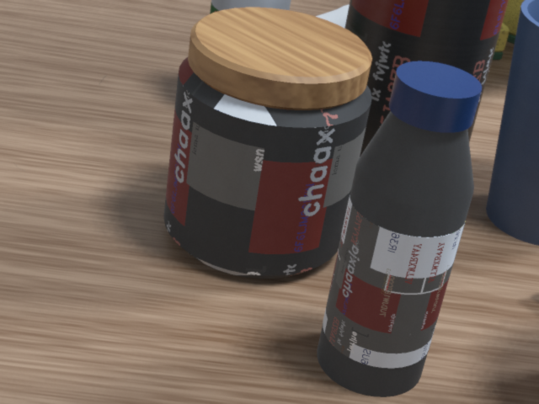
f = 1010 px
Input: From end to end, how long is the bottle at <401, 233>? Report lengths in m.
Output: 0.132m
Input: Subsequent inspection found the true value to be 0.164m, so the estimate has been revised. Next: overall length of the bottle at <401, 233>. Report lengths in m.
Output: 0.164m
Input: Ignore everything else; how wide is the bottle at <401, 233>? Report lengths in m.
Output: 0.053m
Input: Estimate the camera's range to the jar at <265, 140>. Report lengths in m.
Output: 0.51m
